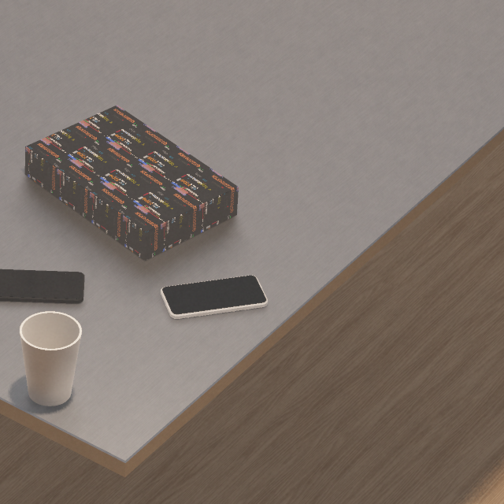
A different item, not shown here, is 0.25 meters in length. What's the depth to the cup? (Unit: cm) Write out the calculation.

True span ≈ 13.2 cm
Opposite edges: (50, 311), (50, 405)
Span in pixels = 405 - 311 = 94 px
Focal length ≈ 2660 px
Depth = focal length × true span / span in pixels = 2660 × 13.2 / 94 = 373.5 cm
